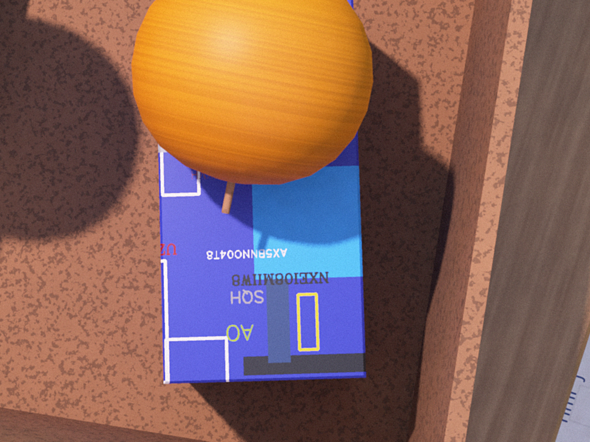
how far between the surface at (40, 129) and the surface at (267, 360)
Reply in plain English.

The distance from the surface at (40, 129) to the surface at (267, 360) is 147 mm.

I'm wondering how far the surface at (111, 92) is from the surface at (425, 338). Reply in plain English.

As the crow flies, the surface at (425, 338) to the surface at (111, 92) is 153 mm.

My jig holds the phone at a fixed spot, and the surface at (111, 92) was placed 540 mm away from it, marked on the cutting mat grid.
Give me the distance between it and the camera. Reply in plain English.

The surface at (111, 92) sits 540 mm from the camera.

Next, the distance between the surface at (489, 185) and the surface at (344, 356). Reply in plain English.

Taking depth into account, the surface at (489, 185) and the surface at (344, 356) are 77 mm apart.

